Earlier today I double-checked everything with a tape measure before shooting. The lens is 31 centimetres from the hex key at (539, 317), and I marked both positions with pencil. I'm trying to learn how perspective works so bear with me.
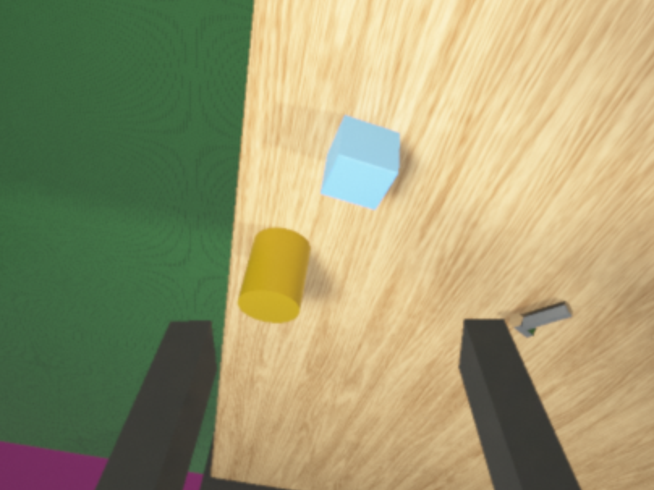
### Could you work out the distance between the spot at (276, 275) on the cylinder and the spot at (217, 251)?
172.2 centimetres

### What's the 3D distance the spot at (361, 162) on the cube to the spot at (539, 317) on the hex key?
16.9 centimetres

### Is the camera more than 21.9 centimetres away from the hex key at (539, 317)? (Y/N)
Y

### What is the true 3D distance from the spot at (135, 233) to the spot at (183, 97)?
69.4 centimetres

